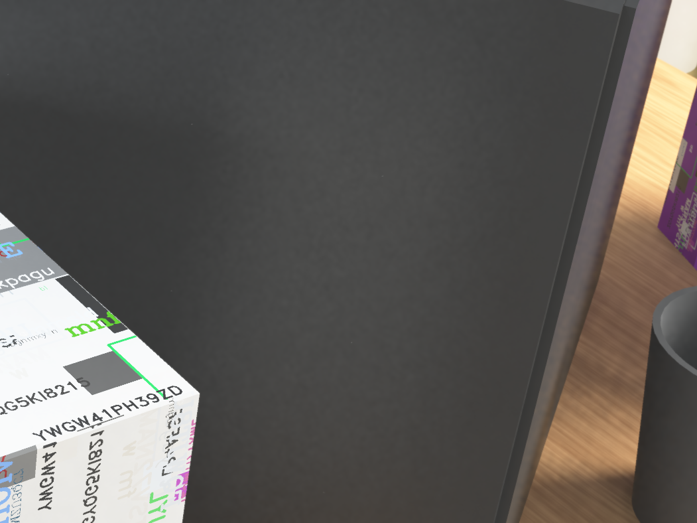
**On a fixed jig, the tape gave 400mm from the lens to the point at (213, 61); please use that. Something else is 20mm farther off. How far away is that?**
420mm

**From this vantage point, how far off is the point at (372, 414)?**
Around 433mm

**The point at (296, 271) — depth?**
Around 420mm

